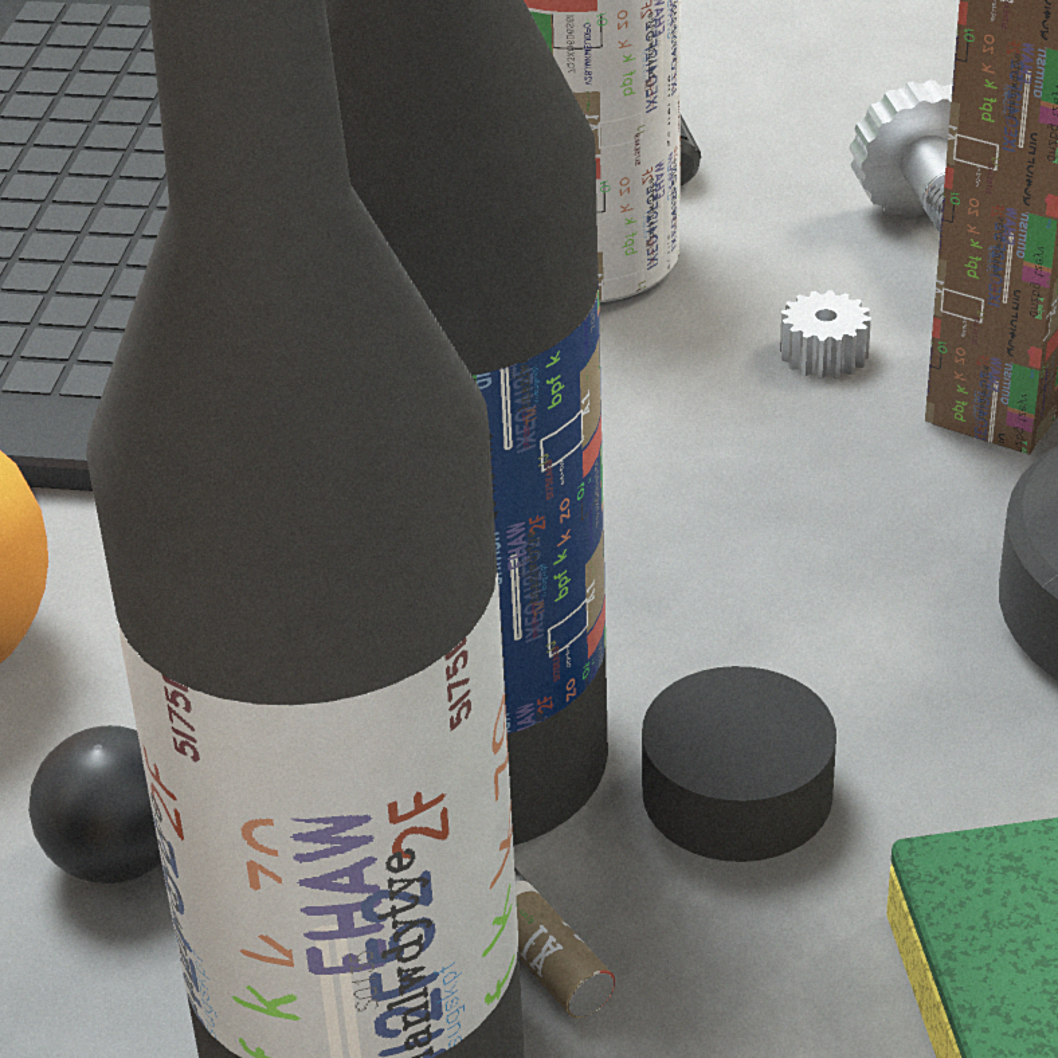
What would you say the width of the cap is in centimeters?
4.9 centimeters
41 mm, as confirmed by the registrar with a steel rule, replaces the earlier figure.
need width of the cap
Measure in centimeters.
4.1 centimeters
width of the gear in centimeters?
2.4 centimeters
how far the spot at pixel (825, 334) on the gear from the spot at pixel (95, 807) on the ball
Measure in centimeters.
25.2 centimeters
